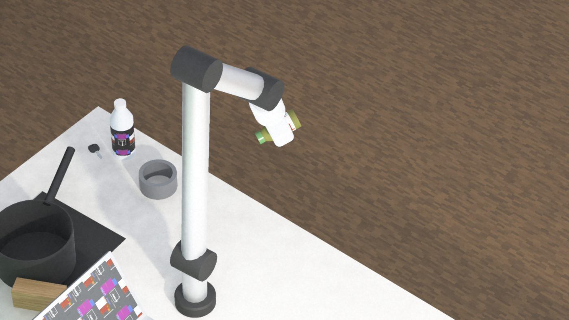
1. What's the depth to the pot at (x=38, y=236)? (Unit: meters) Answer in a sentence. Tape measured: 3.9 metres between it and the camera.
That's 3.9 metres.
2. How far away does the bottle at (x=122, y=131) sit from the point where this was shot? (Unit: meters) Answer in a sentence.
The depth is 4.03 metres.
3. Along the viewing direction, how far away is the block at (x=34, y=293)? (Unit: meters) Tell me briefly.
3.7 metres.
